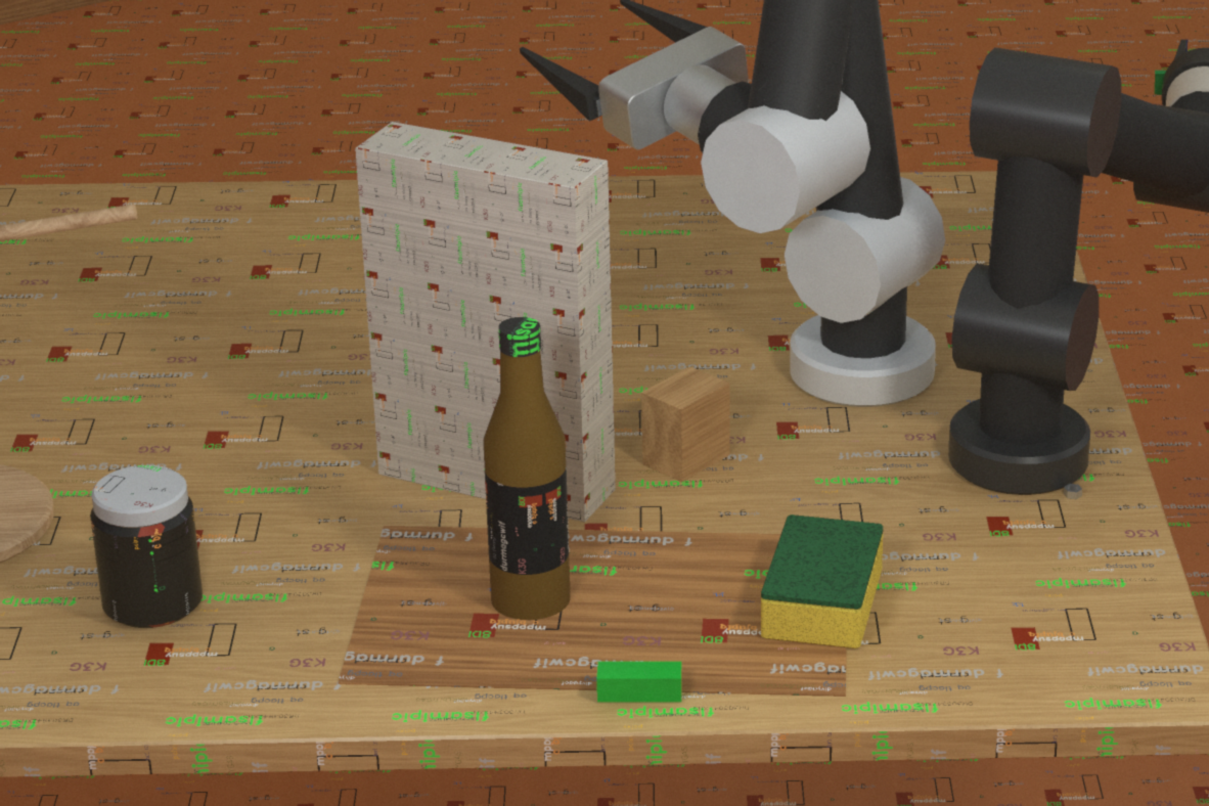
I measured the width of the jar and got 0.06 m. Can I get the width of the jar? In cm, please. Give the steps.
Physical size ≈ 6.0 cm (given)
So the width is 6.0 cm.
